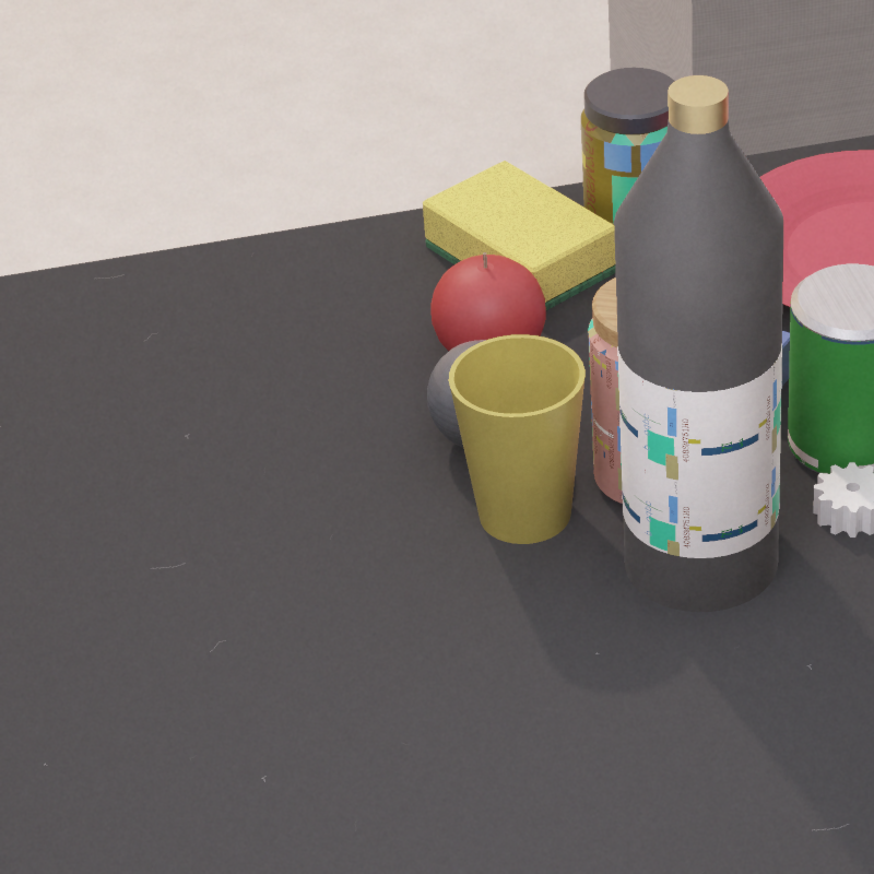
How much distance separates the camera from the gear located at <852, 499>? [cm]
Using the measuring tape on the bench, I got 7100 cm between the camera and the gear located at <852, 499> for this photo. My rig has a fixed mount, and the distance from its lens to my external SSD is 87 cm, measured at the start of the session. I think there's been a mix-up: it looks like 154 cm, not 7100 cm.
